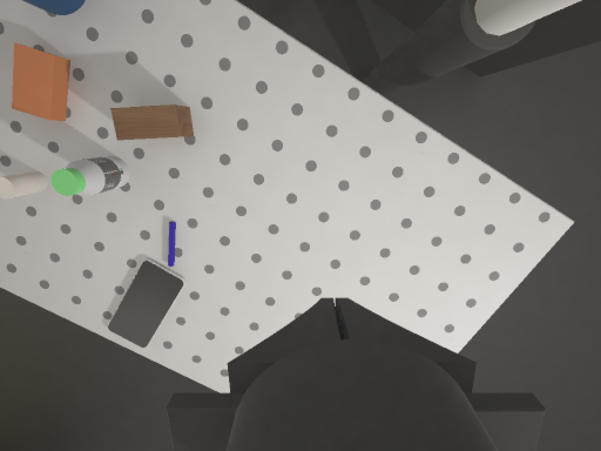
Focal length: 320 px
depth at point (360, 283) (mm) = 485
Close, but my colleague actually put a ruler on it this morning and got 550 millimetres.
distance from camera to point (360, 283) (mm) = 550
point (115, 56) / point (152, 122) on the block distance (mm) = 126
